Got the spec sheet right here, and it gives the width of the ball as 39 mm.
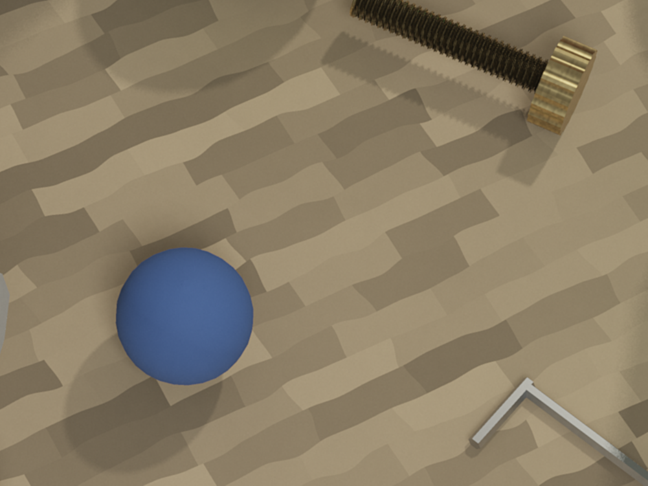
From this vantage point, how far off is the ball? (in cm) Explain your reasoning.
Real span = 3.9 cm (as stated)
Opposite edges: (116, 312), (252, 320)
Span in pixels = sqrt((252 - 116)^2 + (320 - 312)^2) = 136 px
Focal length: about 2750 px
Depth = focal length * real span / span in pixels = 2750 * 3.9 / 136 = 78.9 cm
